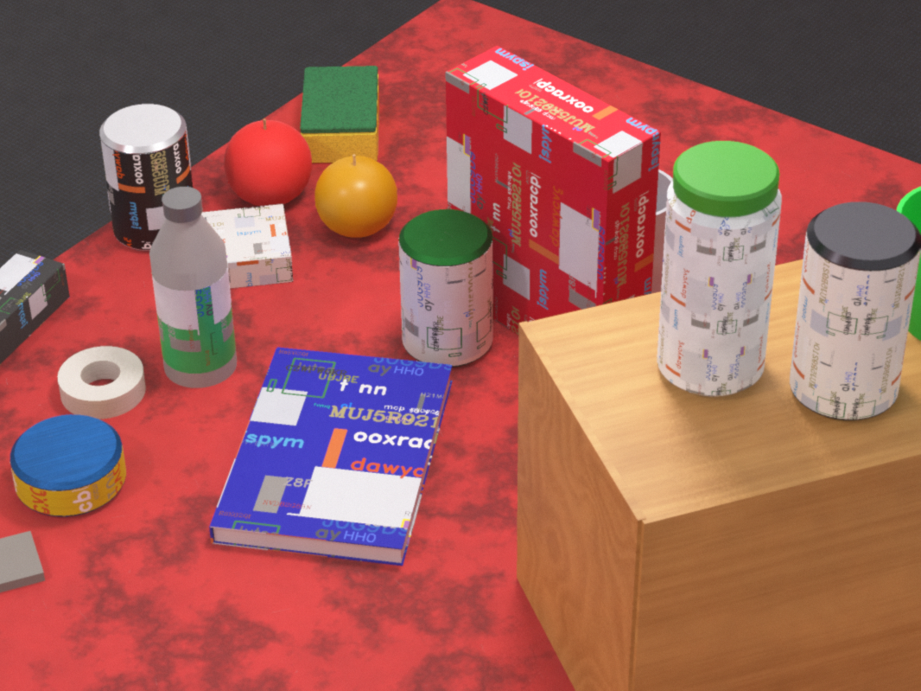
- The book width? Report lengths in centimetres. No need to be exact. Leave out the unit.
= 15
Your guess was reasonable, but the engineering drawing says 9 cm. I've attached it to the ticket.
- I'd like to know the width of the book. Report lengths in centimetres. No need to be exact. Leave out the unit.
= 9
